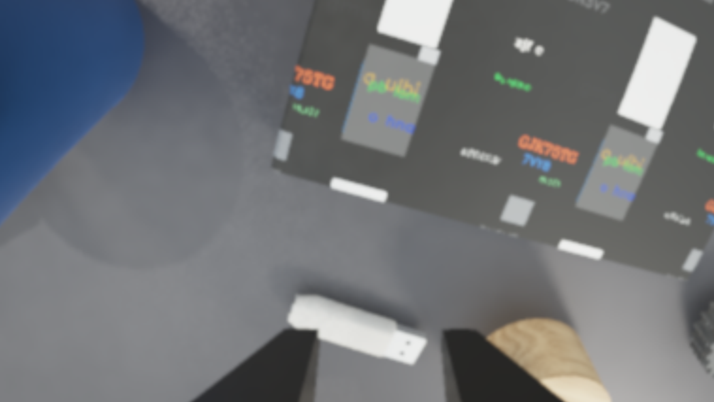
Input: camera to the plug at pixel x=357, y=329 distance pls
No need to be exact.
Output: 18 centimeters
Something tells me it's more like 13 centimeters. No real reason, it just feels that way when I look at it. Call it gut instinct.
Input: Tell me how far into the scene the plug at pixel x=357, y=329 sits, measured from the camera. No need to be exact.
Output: 18 centimeters
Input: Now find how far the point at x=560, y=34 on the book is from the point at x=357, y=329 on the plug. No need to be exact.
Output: 11 centimeters
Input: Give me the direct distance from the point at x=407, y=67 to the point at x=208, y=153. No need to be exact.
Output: 7 centimeters
